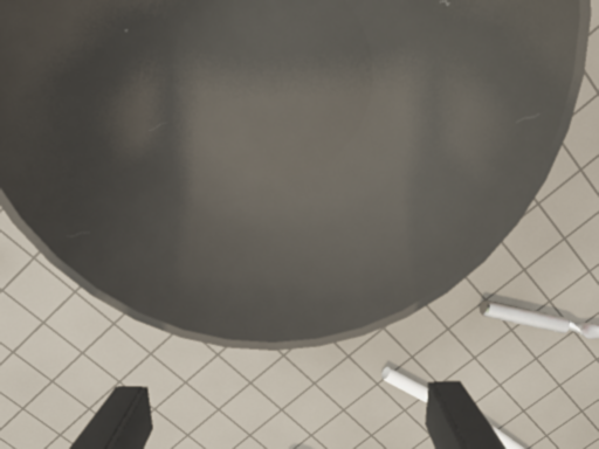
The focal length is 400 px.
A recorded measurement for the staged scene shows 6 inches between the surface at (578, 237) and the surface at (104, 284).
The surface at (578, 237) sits 6 inches from the camera.
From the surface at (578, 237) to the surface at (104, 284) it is 6 inches.
